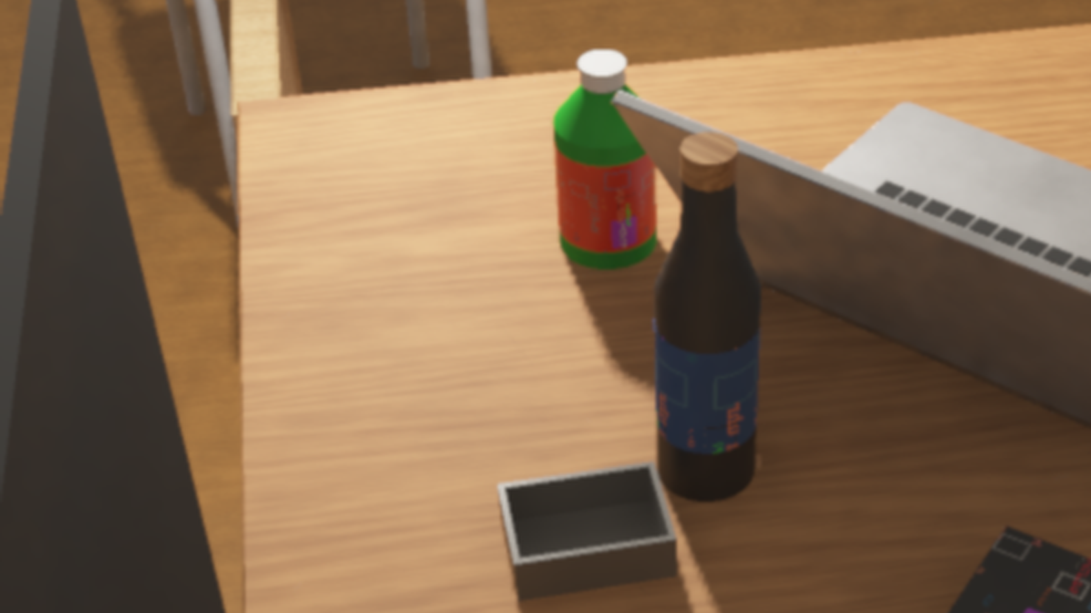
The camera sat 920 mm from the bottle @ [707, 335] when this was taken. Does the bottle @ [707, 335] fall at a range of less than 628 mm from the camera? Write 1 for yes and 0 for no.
0

